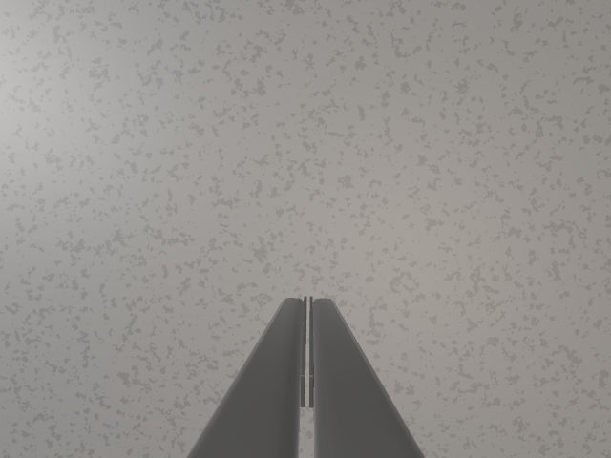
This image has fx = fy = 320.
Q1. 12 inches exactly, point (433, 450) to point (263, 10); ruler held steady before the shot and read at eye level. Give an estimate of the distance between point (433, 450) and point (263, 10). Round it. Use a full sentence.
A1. A straight line from point (433, 450) to point (263, 10) would be 12 inches long.

